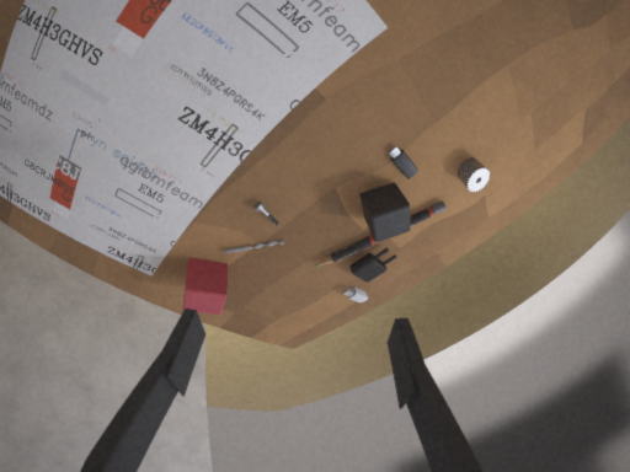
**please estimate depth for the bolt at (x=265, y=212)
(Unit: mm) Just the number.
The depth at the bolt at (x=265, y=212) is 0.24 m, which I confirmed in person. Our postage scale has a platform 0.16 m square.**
240

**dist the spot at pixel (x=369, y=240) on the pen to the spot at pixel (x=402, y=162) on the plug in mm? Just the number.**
98

